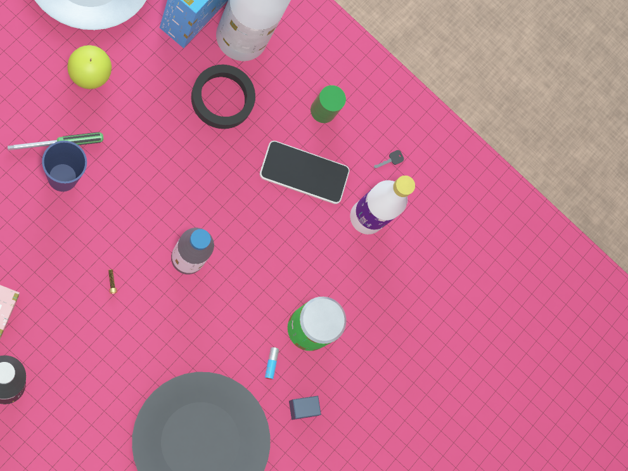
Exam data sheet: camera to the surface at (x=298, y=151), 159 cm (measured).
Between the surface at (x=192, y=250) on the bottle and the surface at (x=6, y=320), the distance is 22 cm.
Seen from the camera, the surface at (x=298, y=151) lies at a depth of 159 cm.
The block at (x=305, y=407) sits 151 cm from the camera.
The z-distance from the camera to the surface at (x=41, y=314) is 149 cm.
